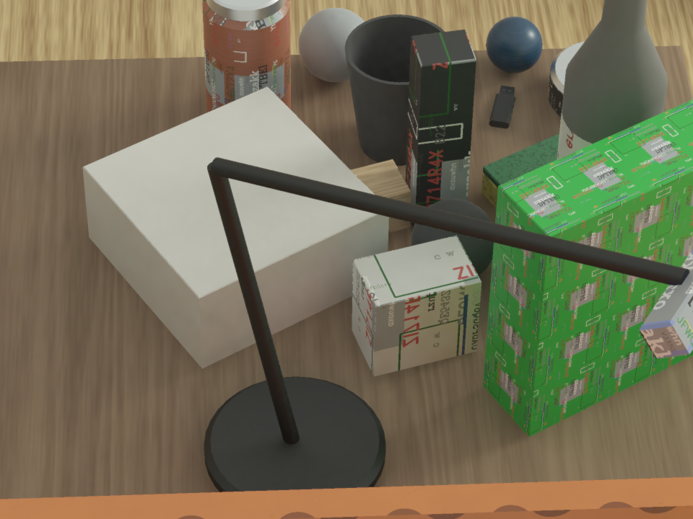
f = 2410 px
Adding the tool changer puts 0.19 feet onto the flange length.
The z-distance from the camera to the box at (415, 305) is 6 feet.
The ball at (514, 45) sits 7 feet from the camera.
